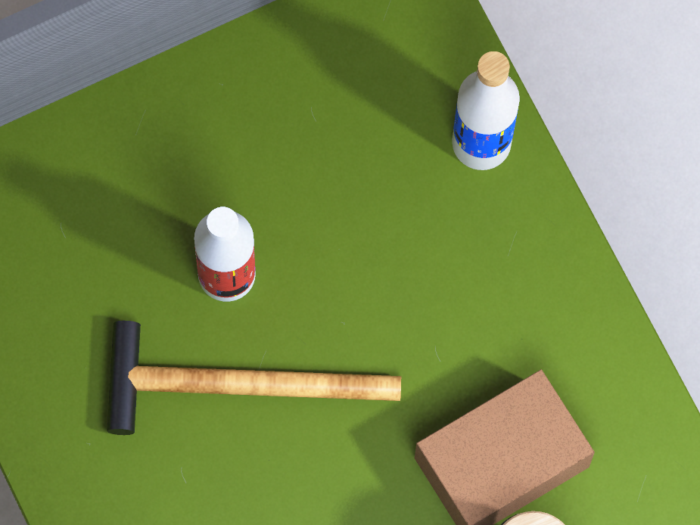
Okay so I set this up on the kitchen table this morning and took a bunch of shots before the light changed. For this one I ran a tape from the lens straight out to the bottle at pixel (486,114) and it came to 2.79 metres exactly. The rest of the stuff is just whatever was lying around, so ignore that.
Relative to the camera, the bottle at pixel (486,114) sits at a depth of 2.79 metres.
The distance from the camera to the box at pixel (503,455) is 2.79 metres.
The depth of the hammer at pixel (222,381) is 2.84 metres.
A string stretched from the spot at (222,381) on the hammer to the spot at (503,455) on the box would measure 0.24 metres.
